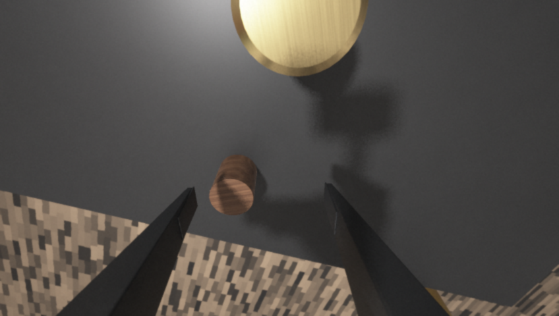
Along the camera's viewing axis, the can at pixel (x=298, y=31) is 101 mm out.
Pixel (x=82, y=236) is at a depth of 1351 mm.
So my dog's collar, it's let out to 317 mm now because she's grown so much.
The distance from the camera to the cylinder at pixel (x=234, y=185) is 230 mm.
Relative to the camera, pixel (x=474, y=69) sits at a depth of 237 mm.
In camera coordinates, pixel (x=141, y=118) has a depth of 253 mm.
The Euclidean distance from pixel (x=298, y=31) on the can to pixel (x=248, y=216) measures 242 mm.
